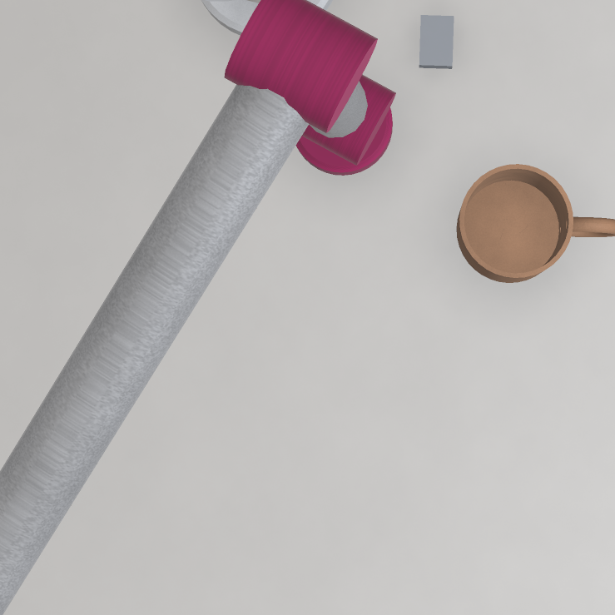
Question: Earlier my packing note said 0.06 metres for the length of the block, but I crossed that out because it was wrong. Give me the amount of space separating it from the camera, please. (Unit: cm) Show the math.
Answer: Real size ≈ 3.5 cm
Endpoints: (435, 67), (437, 16)
Size in pixels = sqrt((437 - 435)^2 + (67 - 16)^2) = 51 px
Focal length ≈ 2600 px
Depth = focal length * real size / size in pixels = 2600 * 3.5 / 51 = 178.4 cm
